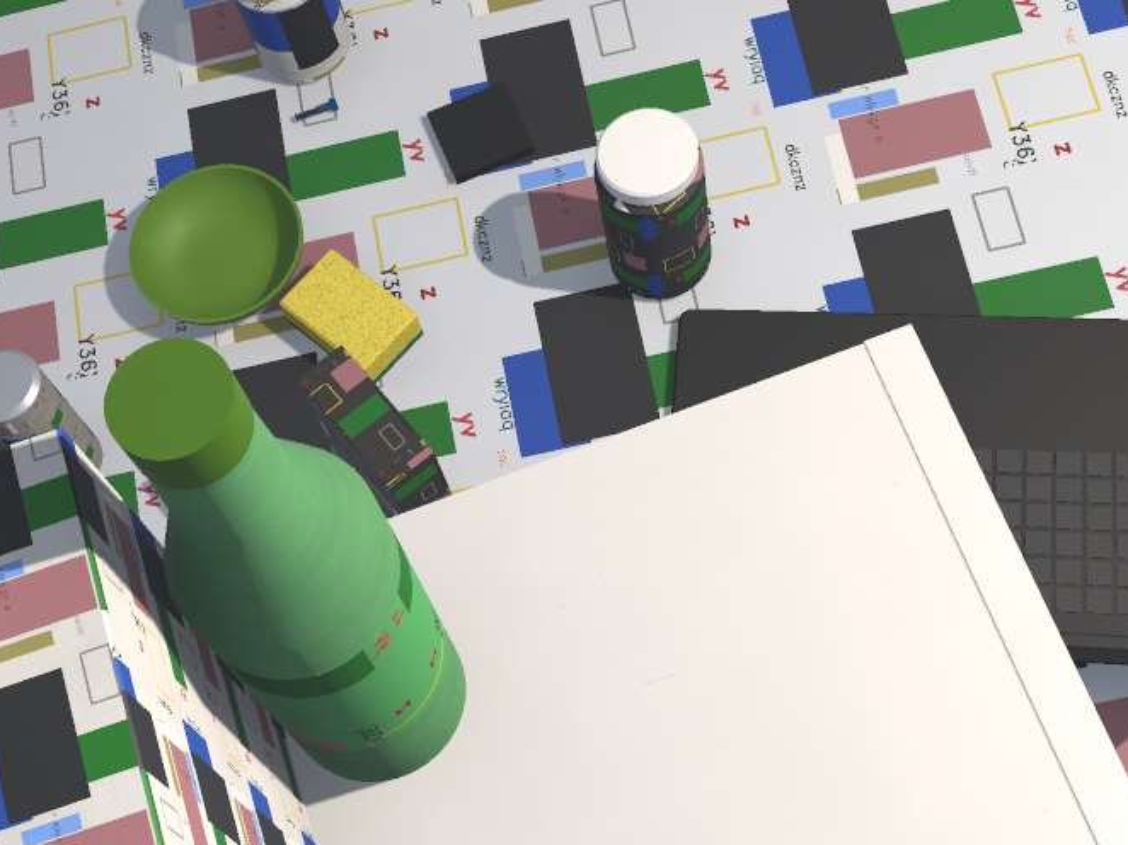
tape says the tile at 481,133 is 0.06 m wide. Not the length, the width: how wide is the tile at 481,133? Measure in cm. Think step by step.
Real size: about 6.0 cm (from the question)
So the width is 6.0 cm.
